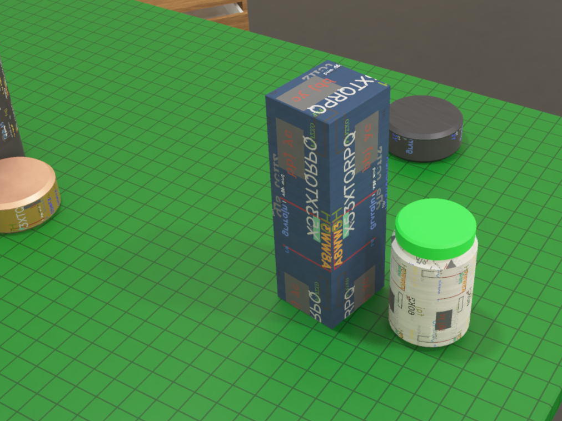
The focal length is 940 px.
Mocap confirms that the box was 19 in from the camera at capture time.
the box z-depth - 19 in.
